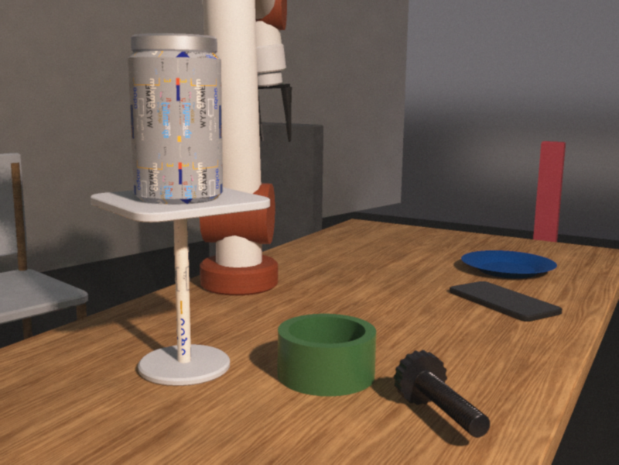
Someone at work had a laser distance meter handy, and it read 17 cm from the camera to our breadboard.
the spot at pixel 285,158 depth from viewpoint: 223.5 cm
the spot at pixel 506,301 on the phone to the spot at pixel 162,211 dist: 51.3 cm
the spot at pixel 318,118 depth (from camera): 552.3 cm
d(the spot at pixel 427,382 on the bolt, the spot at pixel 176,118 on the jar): 31.9 cm
